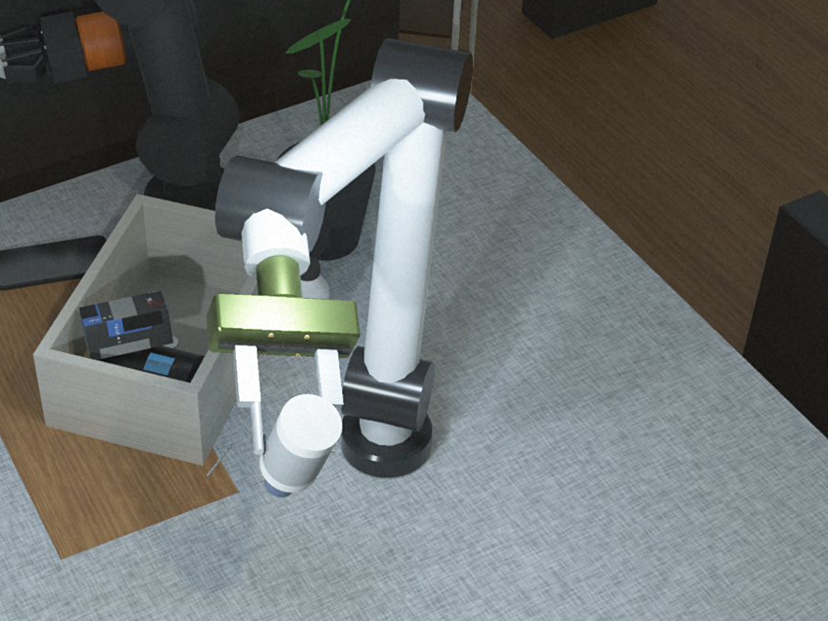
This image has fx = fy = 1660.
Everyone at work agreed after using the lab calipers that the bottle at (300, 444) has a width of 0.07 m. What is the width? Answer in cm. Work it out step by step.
Real size = 7.0 cm, as given
So the width is 7.0 cm.
